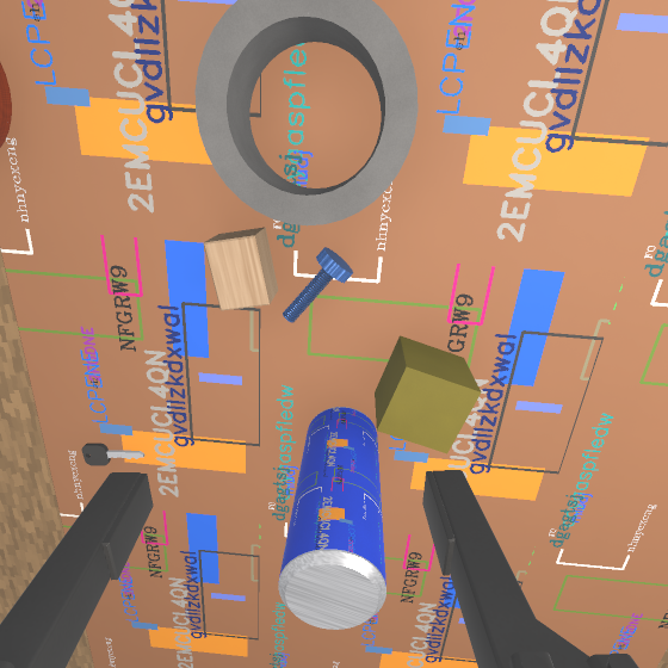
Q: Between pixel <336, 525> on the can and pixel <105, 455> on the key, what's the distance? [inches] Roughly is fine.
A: 9 inches
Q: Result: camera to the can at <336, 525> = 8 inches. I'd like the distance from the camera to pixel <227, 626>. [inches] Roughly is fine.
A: 16 inches
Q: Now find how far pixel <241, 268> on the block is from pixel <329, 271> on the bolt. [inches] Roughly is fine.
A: 2 inches
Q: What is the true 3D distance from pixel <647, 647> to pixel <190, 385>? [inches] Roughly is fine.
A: 17 inches
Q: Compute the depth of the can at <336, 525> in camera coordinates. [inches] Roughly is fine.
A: 8 inches
